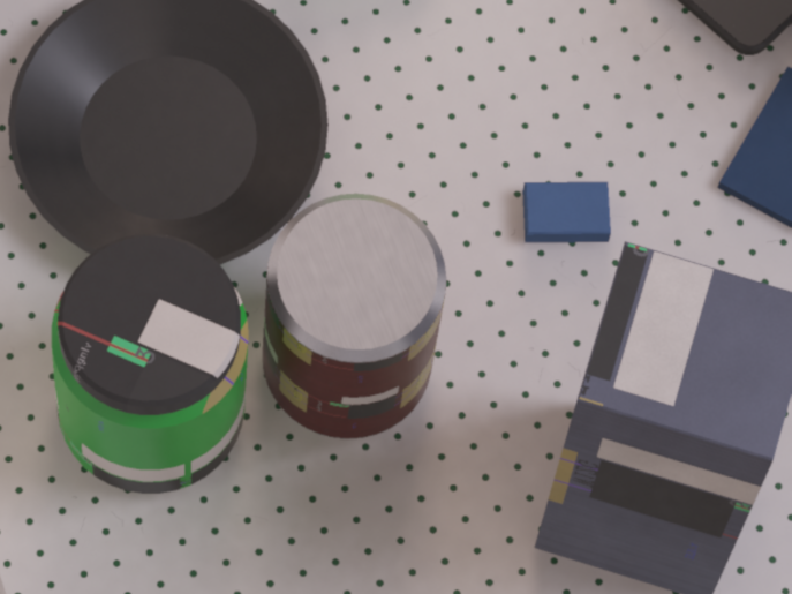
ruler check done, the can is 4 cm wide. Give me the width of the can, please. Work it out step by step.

Actual size ≈ 4.0 cm (as stated)
Answer: 4.0 cm
